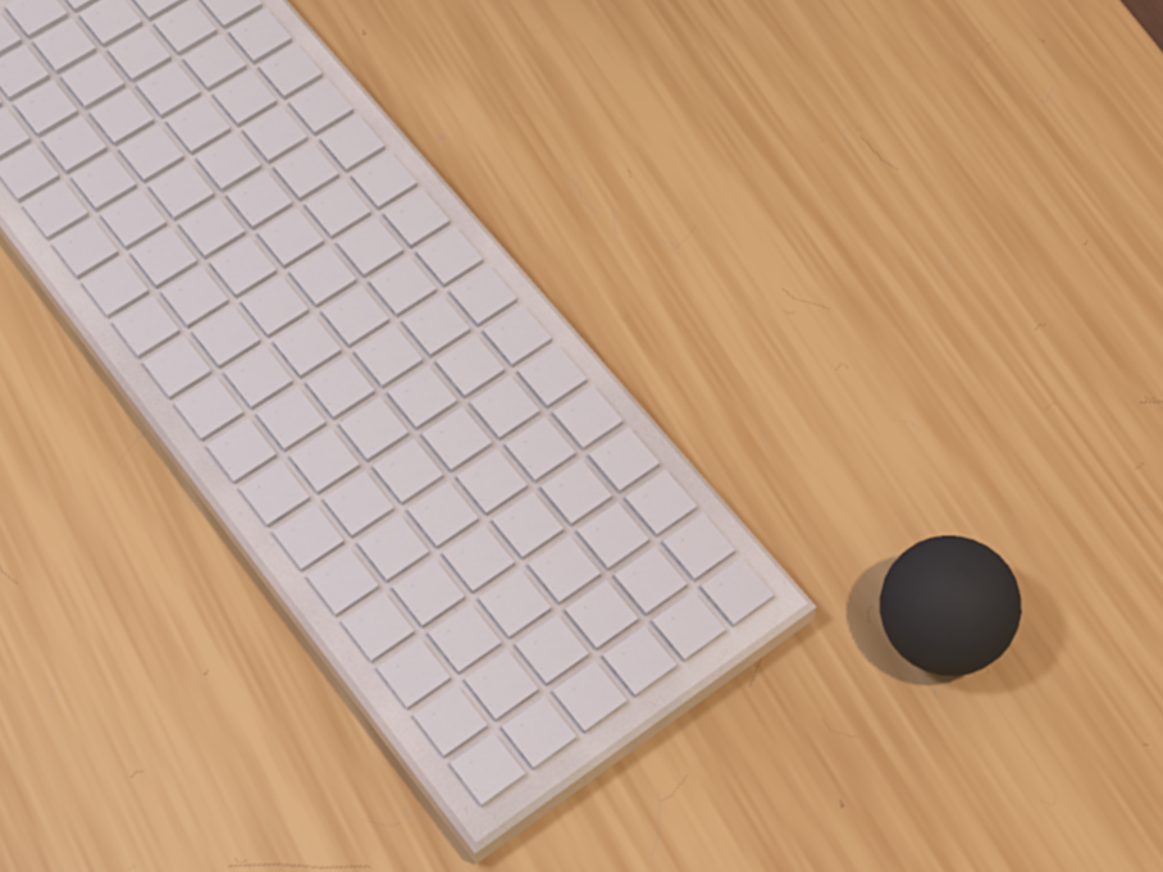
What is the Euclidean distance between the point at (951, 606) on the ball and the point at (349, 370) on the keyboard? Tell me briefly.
0.208 m
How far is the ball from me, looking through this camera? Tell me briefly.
Approximately 0.708 m.
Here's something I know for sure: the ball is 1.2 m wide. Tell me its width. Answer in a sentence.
That 1.2 m doesn't fit this picture. I'd estimate 0.042 m.
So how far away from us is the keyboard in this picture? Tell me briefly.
Approximately 0.775 m.
